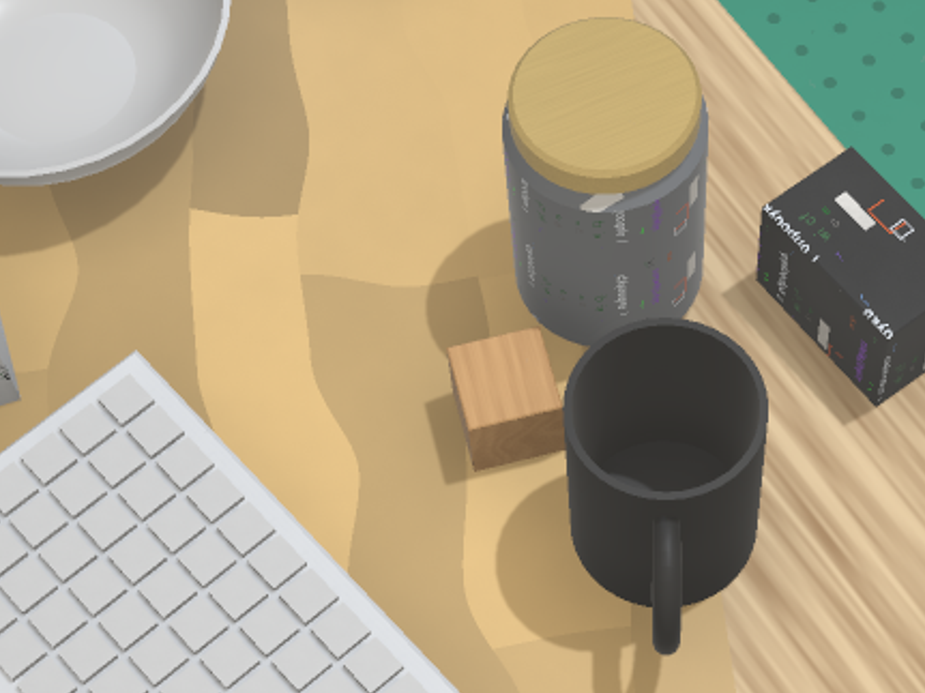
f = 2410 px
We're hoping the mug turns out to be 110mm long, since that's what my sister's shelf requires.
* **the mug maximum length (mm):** 120
